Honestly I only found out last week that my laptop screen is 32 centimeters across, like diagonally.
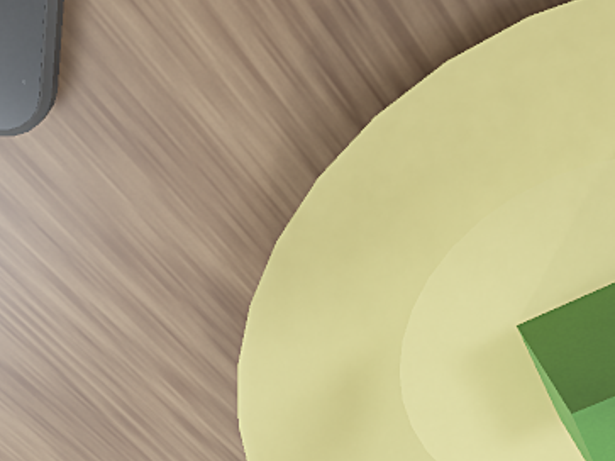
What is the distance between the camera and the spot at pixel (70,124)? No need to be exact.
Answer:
It's 15 centimeters away.
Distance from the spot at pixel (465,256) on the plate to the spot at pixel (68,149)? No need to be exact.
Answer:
Just about 9 centimeters.
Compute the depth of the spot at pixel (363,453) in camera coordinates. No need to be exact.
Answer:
That's 18 centimeters.
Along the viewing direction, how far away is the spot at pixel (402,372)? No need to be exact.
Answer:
Around 17 centimeters.
